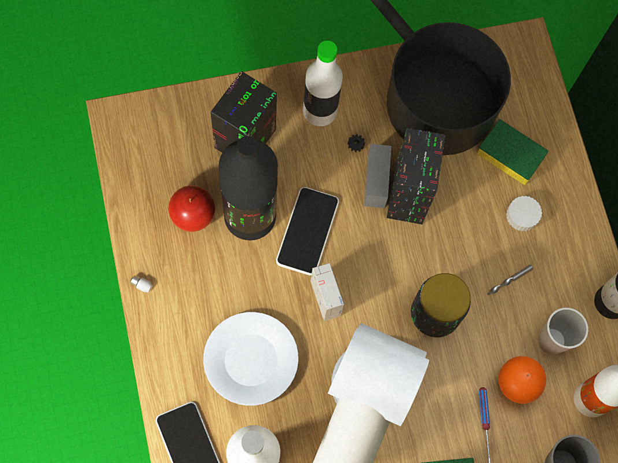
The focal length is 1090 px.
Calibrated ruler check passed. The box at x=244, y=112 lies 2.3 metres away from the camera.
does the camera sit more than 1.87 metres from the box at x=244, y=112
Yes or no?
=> yes
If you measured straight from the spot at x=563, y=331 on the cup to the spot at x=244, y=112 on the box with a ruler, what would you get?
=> 0.84 metres
